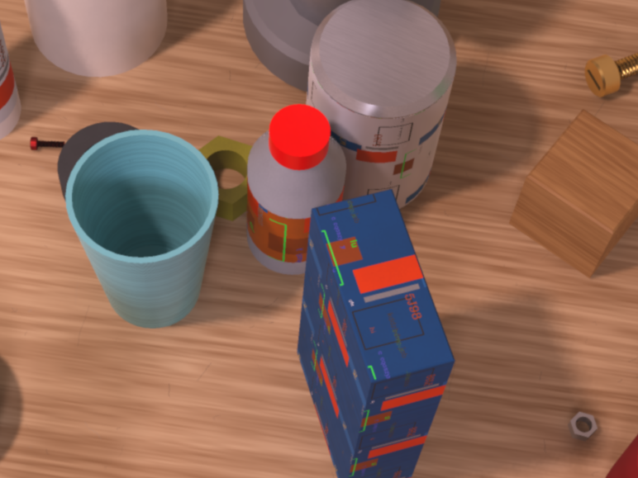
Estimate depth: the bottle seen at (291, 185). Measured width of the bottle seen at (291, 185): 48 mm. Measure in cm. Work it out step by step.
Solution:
Real size = 4.8 cm (given)
Edges: (247, 186), (342, 192)
Size in pixels = sqrt((342 - 247)^2 + (192 - 186)^2) = 95 px
Focal length: about 1410 px
Depth = focal length * real size / size in pixels = 1410 * 4.8 / 95 = 71.2 cm
